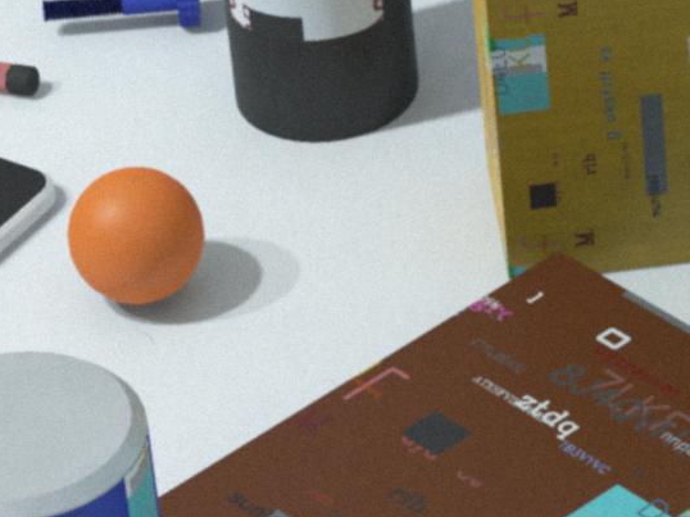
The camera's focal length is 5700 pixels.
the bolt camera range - 1.89m
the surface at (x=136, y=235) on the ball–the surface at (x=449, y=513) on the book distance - 0.16m
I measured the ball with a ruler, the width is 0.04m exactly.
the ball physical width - 0.04m
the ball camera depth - 1.66m
